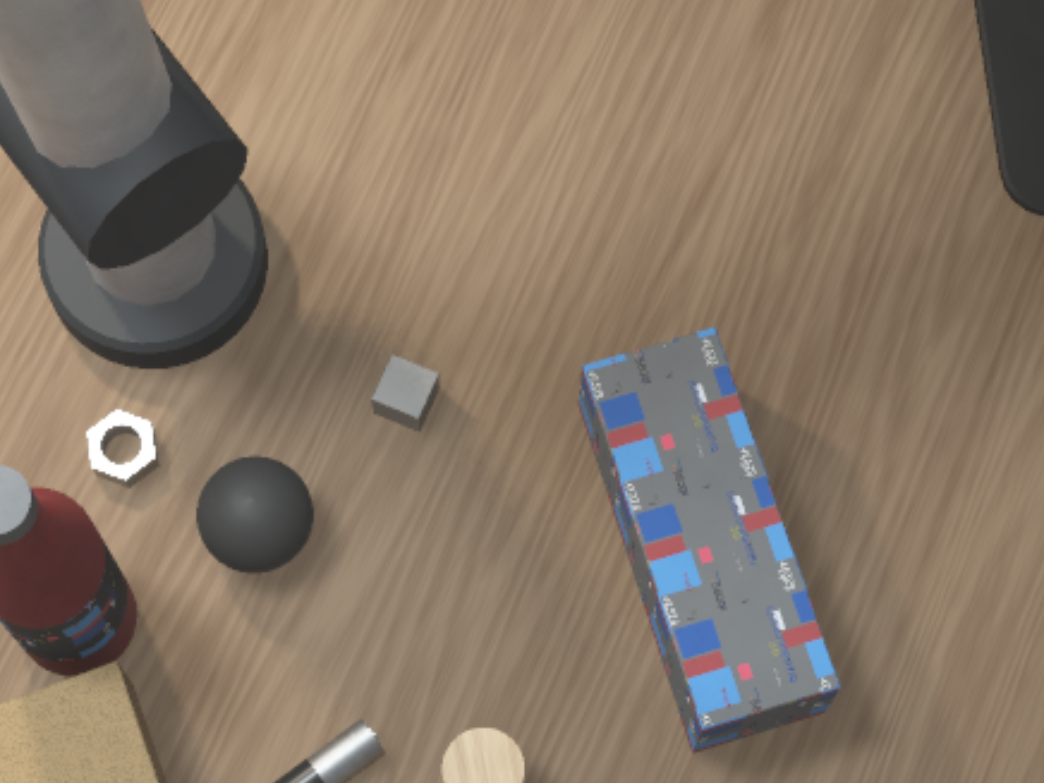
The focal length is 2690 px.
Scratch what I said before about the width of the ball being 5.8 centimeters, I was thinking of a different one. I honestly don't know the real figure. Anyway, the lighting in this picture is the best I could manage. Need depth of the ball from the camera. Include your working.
Real span ≈ 5.7 cm
Endpoints: (213, 556), (296, 473)
Span in pixels = sqrt((296 - 213)^2 + (556 - 473)^2) = 117 px
Distance from the camera = focal length * real span / span in pixels = 2690 * 5.7 / 117 = 131.1 cm
